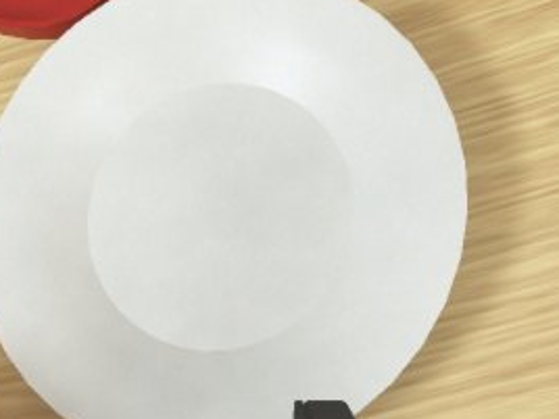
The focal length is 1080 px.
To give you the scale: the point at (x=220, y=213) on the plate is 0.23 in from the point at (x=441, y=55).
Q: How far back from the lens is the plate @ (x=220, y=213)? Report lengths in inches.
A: 13.6 in
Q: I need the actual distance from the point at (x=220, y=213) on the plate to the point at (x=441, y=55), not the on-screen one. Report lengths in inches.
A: That 0.23 in doesn't fit this picture. I'd estimate 3.3 in.
